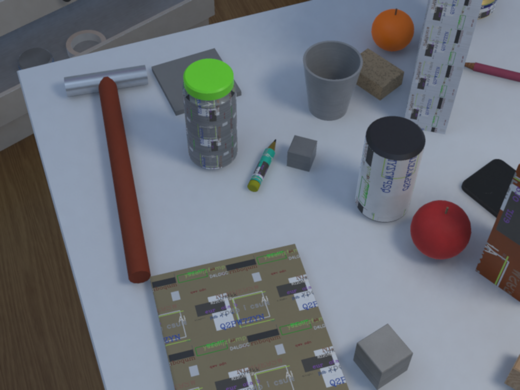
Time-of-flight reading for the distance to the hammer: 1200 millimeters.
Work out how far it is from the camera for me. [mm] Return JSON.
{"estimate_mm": 1200}

